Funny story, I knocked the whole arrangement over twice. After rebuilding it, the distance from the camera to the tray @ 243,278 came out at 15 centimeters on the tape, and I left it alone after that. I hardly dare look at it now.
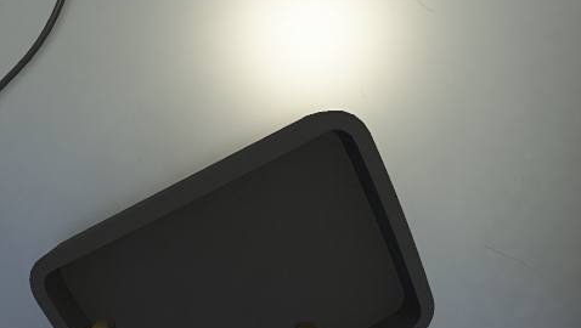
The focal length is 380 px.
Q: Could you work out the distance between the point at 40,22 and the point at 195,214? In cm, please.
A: around 10 centimeters
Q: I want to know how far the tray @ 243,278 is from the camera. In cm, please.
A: 15 centimeters
